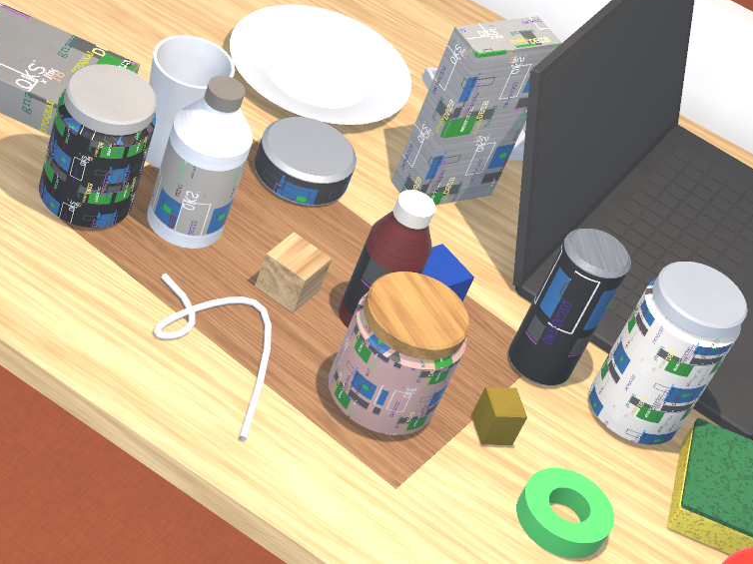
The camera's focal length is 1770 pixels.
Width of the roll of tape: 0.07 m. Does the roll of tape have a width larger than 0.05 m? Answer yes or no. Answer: Yes.
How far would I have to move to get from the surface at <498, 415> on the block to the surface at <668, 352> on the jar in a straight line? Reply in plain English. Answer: 0.14 m
